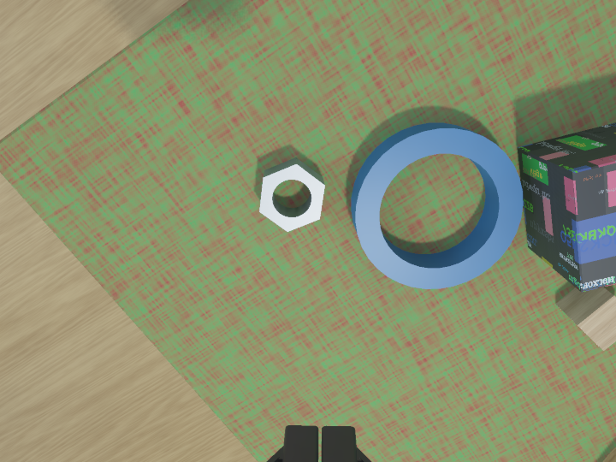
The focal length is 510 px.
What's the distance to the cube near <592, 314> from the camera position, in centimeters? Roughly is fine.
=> 34 cm
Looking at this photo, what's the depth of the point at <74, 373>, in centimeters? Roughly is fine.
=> 118 cm
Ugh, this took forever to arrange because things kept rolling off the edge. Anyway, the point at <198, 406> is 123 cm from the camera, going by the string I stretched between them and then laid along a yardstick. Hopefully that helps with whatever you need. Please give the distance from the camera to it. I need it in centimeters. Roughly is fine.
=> 123 cm
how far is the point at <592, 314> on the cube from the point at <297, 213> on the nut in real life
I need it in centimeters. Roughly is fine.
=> 21 cm
